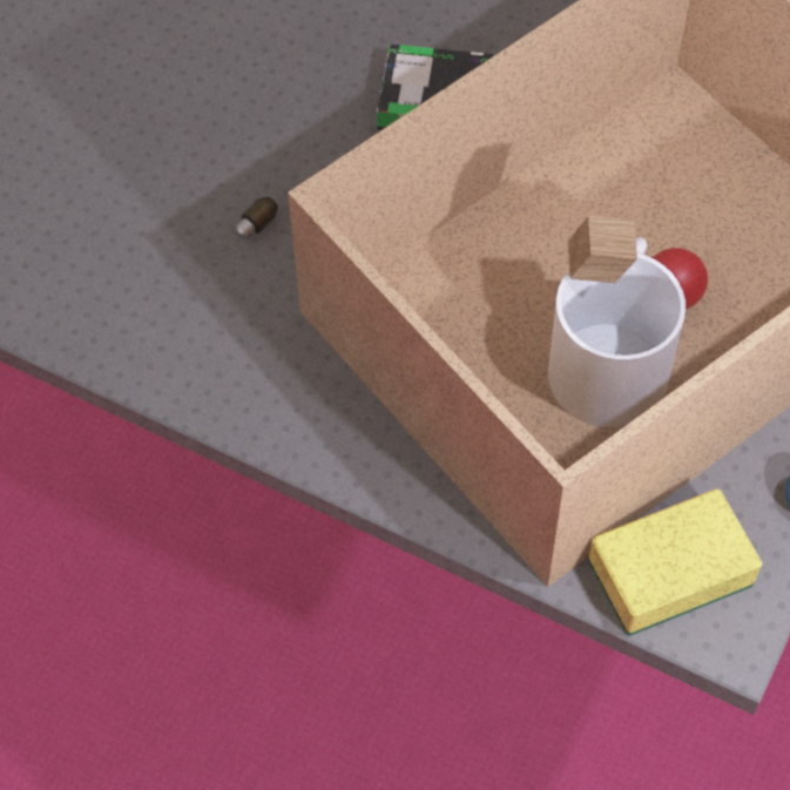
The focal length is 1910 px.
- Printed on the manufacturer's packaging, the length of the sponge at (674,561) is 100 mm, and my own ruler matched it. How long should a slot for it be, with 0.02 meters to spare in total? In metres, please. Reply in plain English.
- That would be 0.12 meters.
